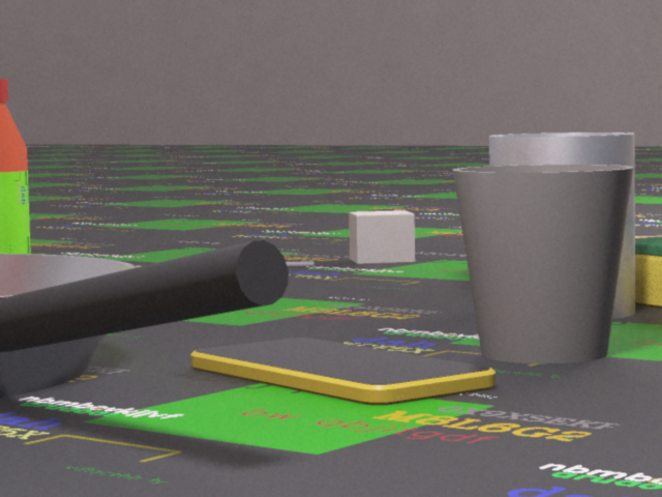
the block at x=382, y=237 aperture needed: 5cm.
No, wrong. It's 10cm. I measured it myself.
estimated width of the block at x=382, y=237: 10cm.
